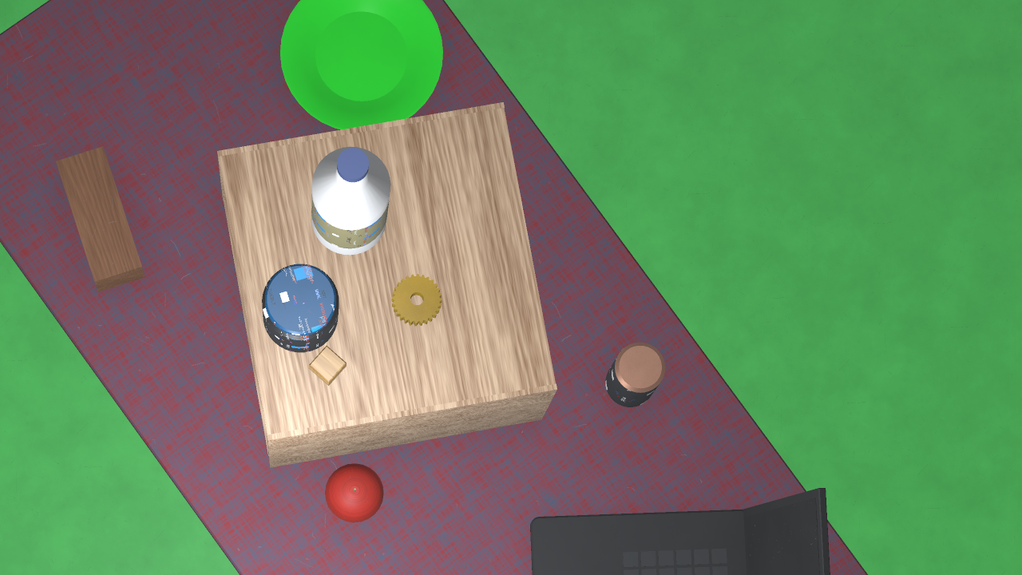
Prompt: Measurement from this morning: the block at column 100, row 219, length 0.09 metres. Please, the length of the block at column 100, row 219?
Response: 0.09 metres.

